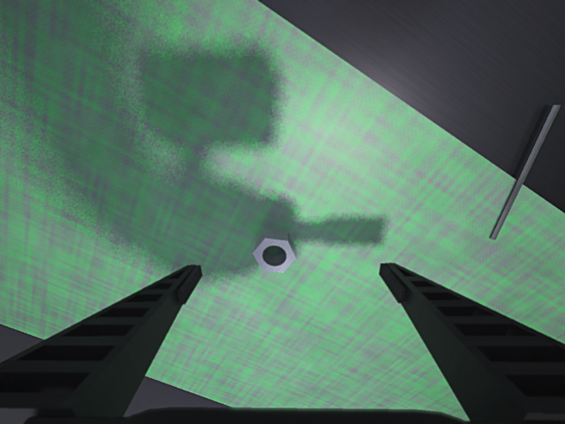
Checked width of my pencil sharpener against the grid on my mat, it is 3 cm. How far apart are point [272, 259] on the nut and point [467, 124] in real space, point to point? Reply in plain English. Measured in 3D, the distance from point [272, 259] on the nut to point [467, 124] is 14.5 cm.
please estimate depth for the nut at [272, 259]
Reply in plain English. The nut at [272, 259] has a depth from the camera of 14.7 cm.
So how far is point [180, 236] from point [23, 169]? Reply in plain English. Between point [180, 236] and point [23, 169], the distance is 11 cm.
